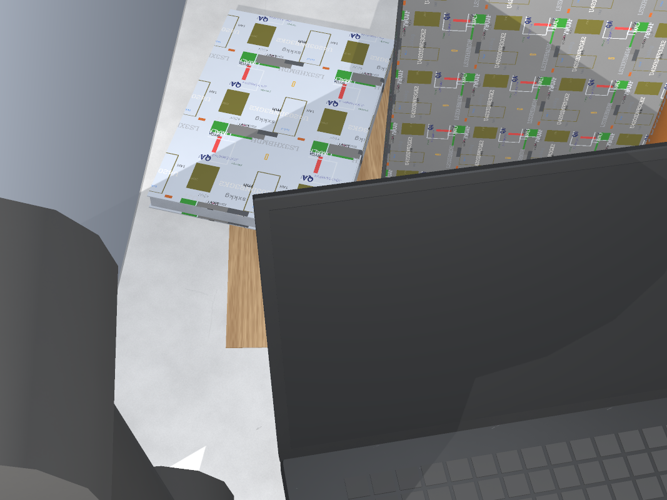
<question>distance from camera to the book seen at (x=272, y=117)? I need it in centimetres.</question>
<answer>97.6 cm or so.</answer>
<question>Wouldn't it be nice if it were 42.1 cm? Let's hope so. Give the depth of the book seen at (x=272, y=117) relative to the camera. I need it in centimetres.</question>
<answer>The book seen at (x=272, y=117) sits about 97.6 cm away.</answer>
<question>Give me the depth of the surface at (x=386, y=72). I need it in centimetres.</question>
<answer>The depth is 101.6 cm.</answer>
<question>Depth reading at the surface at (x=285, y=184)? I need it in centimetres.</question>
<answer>The depth is 92.9 cm.</answer>
